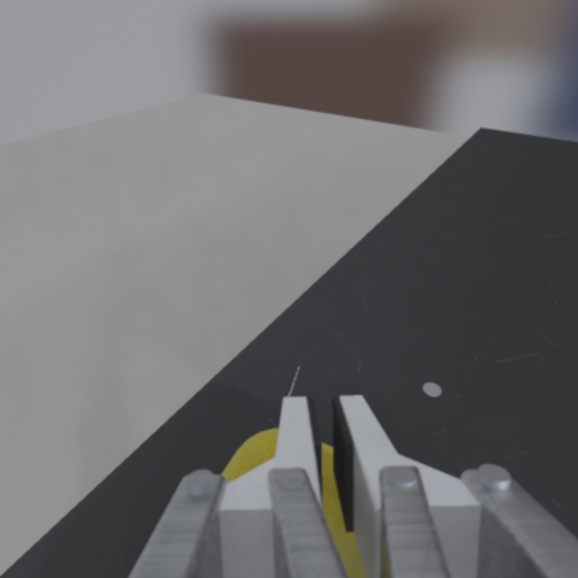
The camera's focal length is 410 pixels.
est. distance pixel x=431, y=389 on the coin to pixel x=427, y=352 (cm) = 6
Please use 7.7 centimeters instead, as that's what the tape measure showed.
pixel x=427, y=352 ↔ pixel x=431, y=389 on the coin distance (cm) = 7.7
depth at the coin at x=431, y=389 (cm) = 60.1
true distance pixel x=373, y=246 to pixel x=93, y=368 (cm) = 180.7
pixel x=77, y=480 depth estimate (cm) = 167.3
